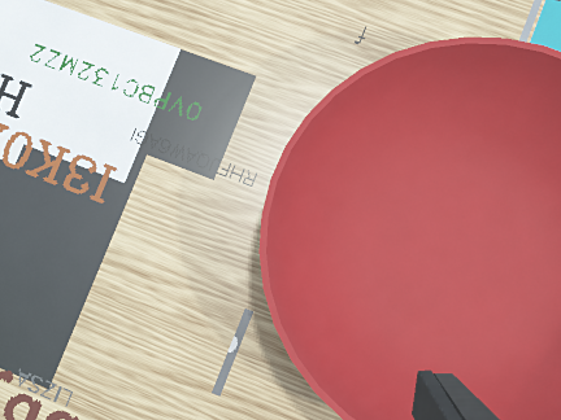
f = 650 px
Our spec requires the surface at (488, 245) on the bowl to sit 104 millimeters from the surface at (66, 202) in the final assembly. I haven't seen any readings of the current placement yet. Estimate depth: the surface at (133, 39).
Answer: Estimated at 343 millimeters.
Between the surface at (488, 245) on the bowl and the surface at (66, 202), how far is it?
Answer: Somewhere around 209 millimeters.
